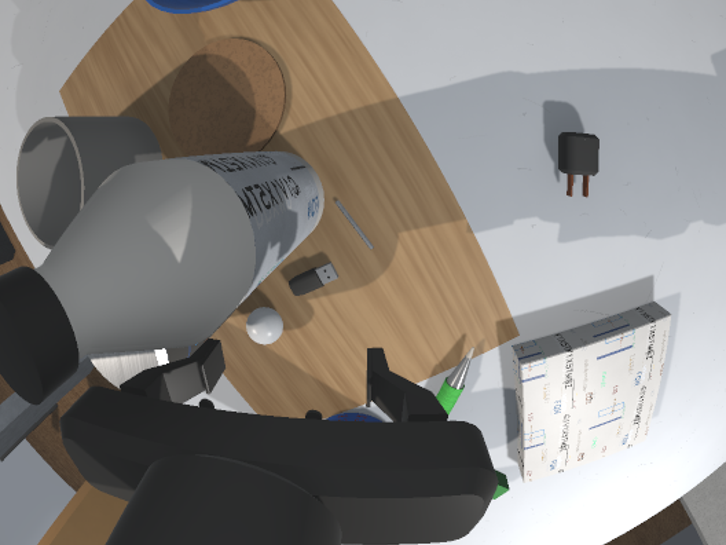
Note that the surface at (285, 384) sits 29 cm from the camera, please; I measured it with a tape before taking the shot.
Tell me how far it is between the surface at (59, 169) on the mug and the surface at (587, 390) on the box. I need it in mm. 463
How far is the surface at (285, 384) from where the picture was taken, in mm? 290
